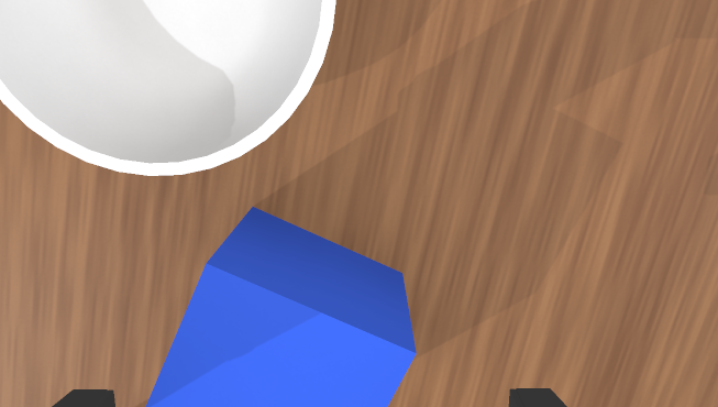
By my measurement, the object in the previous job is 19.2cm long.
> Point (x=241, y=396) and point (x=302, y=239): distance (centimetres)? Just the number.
4.6
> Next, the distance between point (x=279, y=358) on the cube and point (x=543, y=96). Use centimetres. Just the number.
9.6
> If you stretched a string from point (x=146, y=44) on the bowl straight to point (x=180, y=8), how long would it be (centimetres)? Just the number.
1.3
